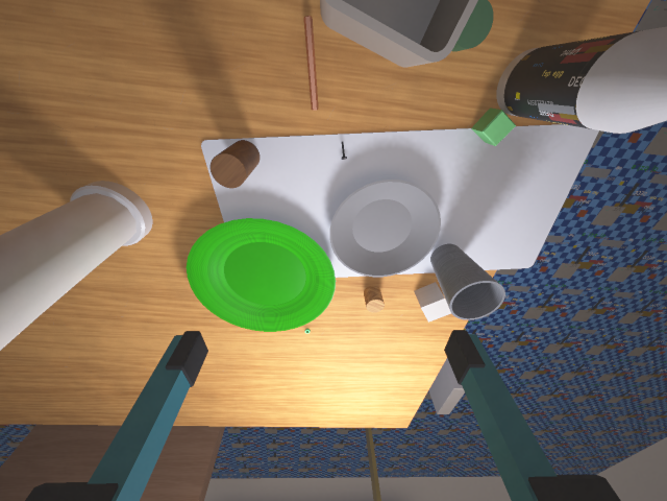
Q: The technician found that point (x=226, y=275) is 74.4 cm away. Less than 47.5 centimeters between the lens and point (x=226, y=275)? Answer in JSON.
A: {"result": false}
